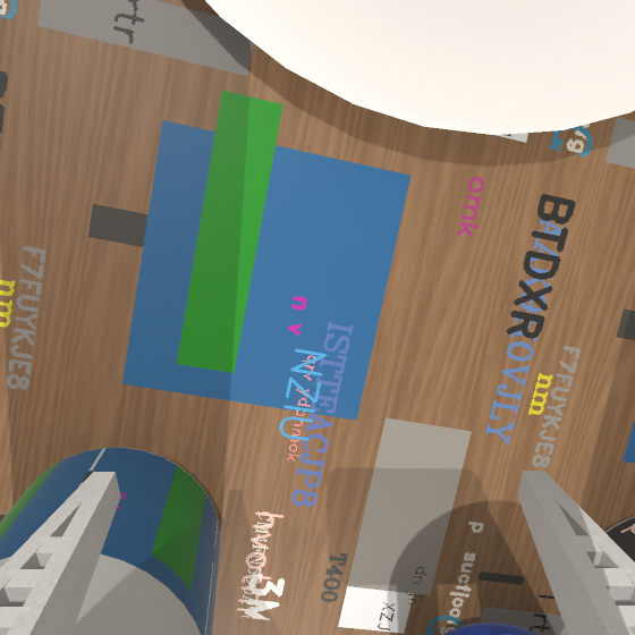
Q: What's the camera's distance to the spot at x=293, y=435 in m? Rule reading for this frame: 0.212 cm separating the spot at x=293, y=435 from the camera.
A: I think there's been a mix-up: it looks like 0.212 m, not 0.212 cm.
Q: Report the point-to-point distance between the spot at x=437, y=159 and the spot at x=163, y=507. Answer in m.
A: 0.147 m
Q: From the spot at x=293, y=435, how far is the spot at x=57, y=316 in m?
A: 0.093 m
